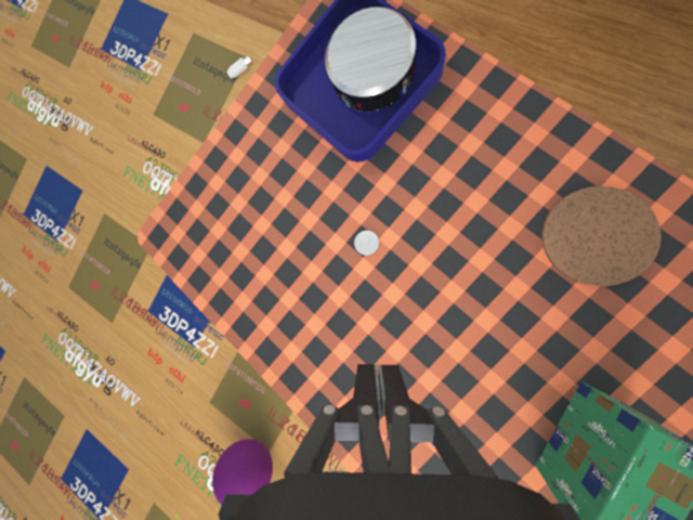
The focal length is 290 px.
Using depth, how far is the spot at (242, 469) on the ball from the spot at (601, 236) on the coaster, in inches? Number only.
15
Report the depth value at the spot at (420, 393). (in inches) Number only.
11
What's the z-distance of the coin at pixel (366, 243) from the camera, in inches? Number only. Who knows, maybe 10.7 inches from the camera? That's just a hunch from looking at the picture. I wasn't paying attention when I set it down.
11.6
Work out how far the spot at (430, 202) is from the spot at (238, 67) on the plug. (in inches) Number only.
10.6
